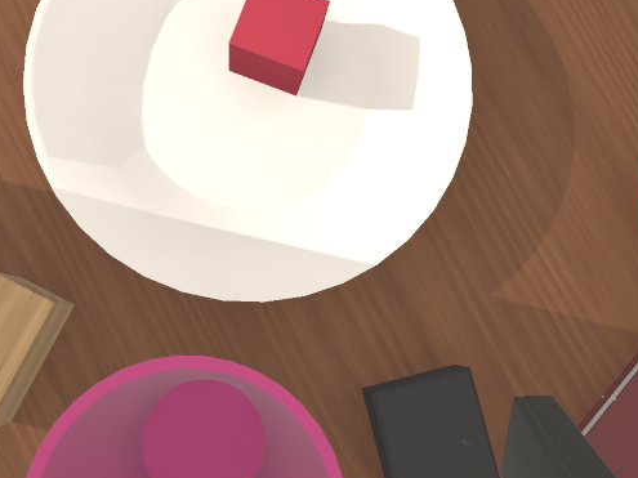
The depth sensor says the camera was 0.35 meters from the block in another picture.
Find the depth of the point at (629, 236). 0.296 meters
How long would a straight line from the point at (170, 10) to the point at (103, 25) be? 0.028 meters
